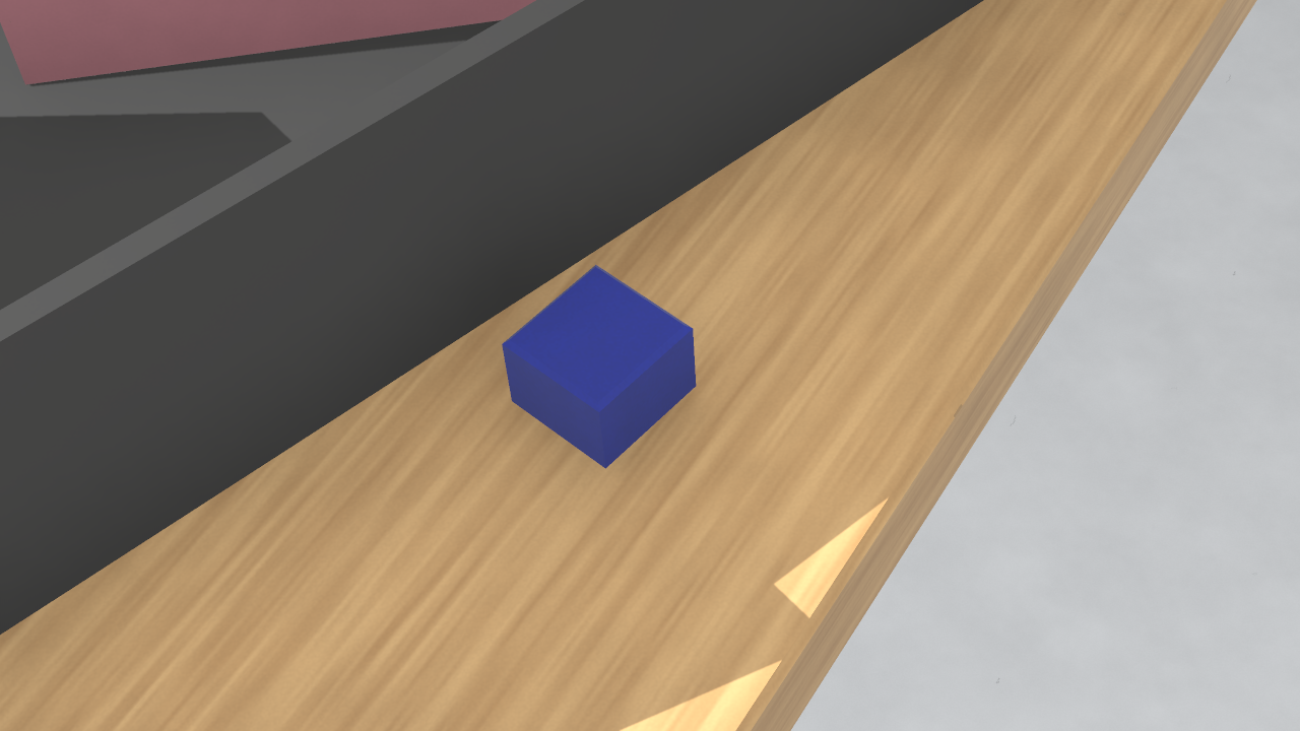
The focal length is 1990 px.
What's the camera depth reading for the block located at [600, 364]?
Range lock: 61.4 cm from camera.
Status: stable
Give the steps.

Distance ≈ 61.4 cm, as given
Answer: 61.4 cm
